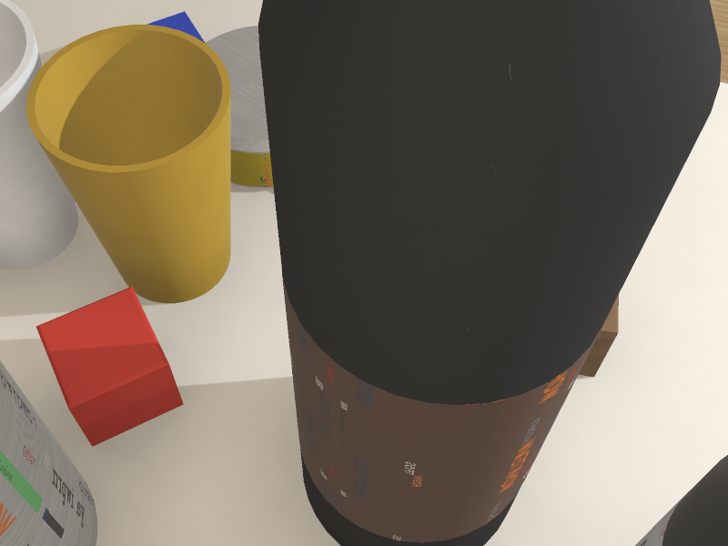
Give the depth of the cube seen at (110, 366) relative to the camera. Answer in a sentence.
Seen from the camera, the cube seen at (110, 366) lies at a depth of 34.2 cm.
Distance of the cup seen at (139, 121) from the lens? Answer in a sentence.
The z-distance from the camera to the cup seen at (139, 121) is 38.1 cm.
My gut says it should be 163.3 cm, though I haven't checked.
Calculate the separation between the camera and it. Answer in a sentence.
Measured from the camera, the cup seen at (139, 121) is 38.1 cm away.
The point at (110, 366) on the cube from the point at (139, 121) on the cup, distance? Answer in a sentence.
Measured point to point, the point at (110, 366) on the cube and the point at (139, 121) on the cup are 10.8 cm apart.
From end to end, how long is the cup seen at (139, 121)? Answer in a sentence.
The overall length of the cup seen at (139, 121) works out to 11.6 cm.
